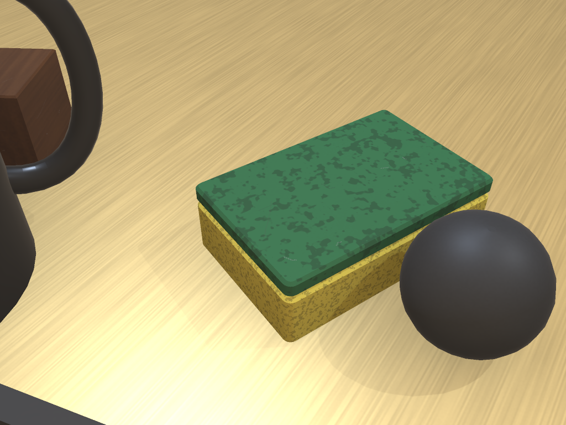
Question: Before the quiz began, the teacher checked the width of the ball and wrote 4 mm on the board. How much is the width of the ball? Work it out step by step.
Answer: 4 mm can't be right, so I'll go by the picture.
Depth ≈ 16.2 cm
Edge pixels: (404, 307), (551, 261)
Span in the image = sqrt((551 - 404)^2 + (307 - 261)^2) = 154 px
Focal length ≈ 590 px
Physical span = depth * span in the image / focal length = 16.2 * 154 / 590 = 4.2 cm
